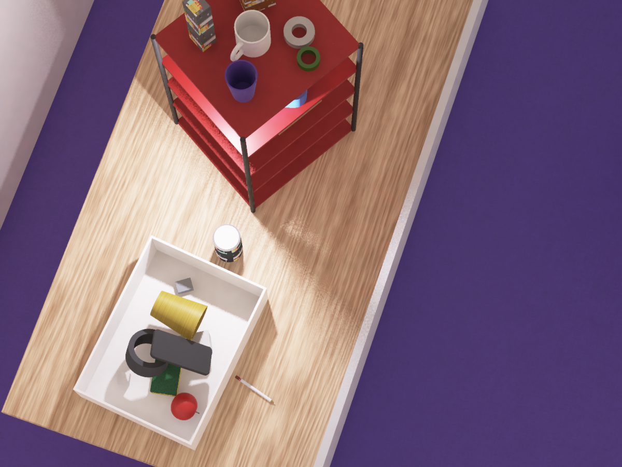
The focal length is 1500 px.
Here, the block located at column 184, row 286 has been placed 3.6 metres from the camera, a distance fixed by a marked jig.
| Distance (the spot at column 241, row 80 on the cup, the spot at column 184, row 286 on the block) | 0.66 metres |
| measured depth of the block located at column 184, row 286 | 3.6 metres |
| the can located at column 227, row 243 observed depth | 3.52 metres |
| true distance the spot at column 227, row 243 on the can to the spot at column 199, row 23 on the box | 0.68 metres |
